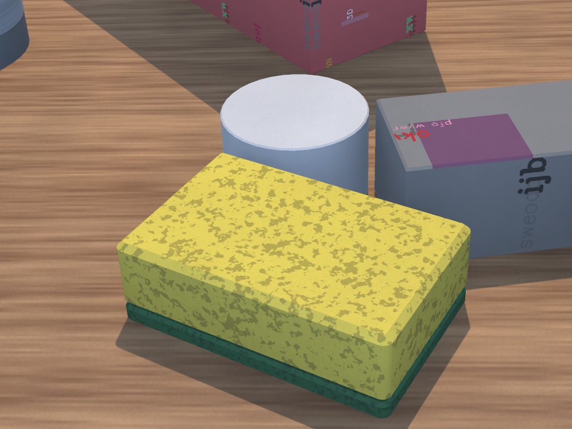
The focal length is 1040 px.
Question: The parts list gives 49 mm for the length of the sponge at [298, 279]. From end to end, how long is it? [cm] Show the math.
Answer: True span = 4.9 cm (from the question)
There's nothing to calculate: the length is 4.9 cm.
